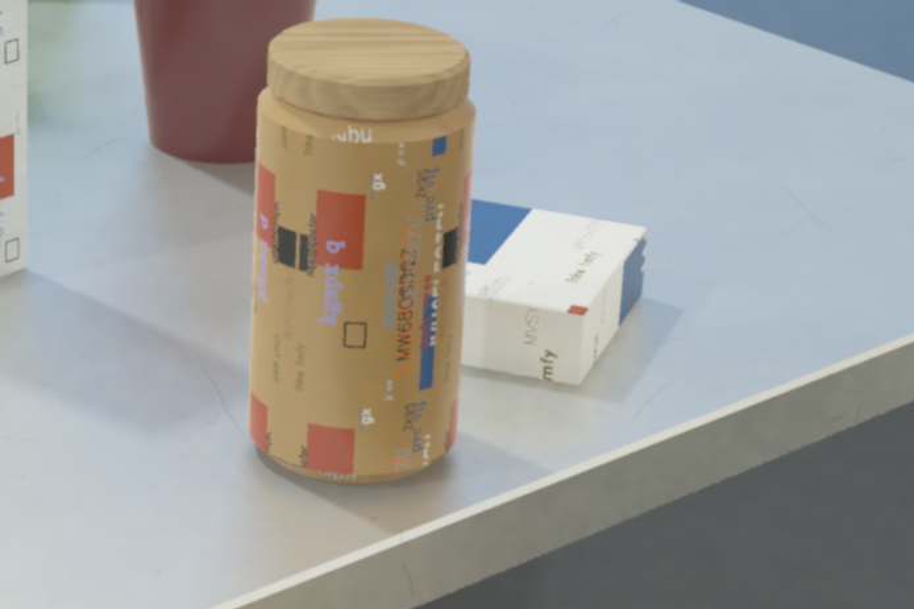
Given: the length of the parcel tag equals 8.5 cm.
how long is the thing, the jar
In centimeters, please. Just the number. 15.3
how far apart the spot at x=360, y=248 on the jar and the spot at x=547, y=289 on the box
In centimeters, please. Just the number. 14.4
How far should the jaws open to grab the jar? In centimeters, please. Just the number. 7
